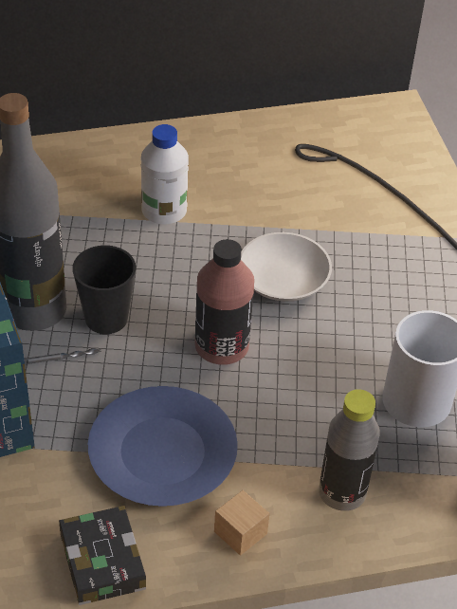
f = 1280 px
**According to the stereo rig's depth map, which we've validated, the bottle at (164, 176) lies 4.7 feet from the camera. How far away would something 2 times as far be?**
It works out to 9.4 feet.

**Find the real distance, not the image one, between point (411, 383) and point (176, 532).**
I get 0.9 feet.

